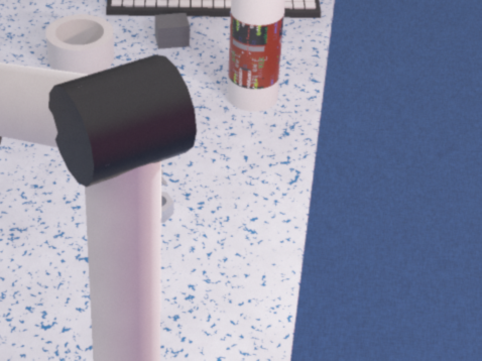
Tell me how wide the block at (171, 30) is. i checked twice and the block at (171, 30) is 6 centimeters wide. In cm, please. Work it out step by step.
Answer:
Real size = 6.0 cm, as given
So the width is 6.0 cm.
